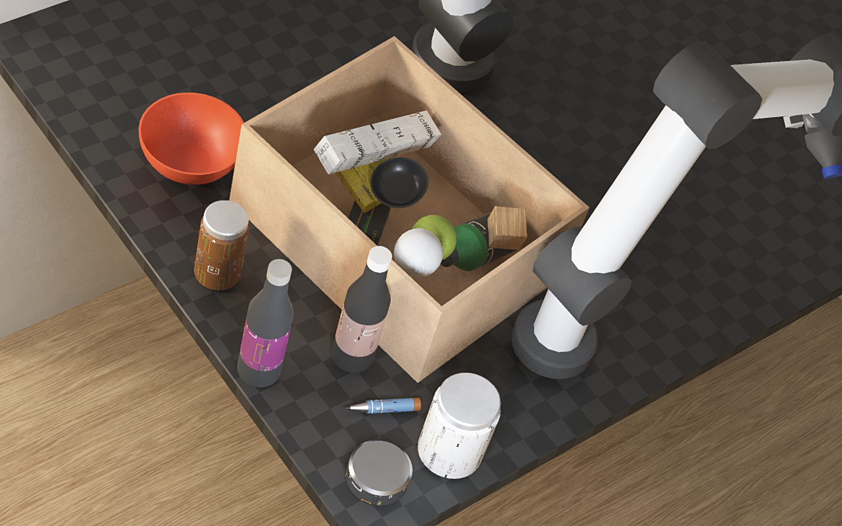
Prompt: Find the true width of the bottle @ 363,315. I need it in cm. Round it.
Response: about 6 cm

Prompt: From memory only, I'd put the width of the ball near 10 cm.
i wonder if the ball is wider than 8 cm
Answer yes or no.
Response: no

